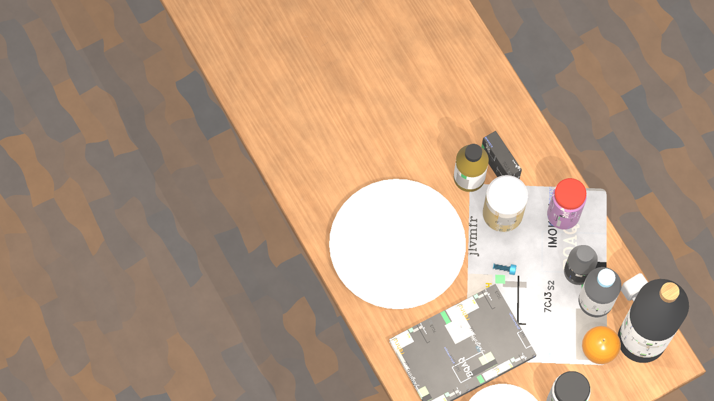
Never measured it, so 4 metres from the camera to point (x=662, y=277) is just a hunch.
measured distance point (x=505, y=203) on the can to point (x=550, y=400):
0.36 metres
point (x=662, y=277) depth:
4.04 metres
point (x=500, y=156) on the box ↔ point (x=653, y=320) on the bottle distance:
0.45 metres
